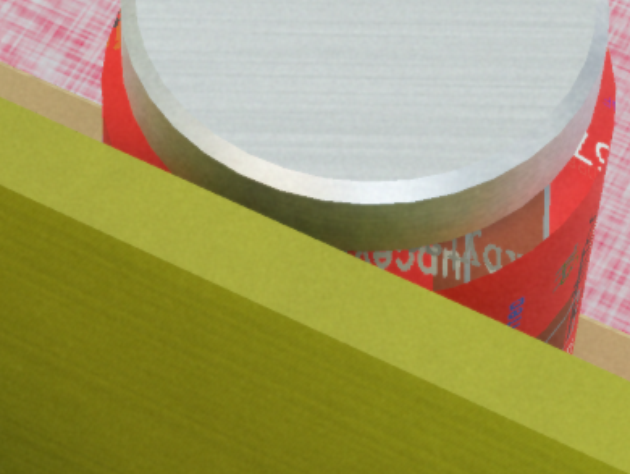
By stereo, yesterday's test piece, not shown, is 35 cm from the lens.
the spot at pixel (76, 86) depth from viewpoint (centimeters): 163.9
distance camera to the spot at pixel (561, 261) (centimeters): 46.3
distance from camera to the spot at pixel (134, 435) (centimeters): 45.9
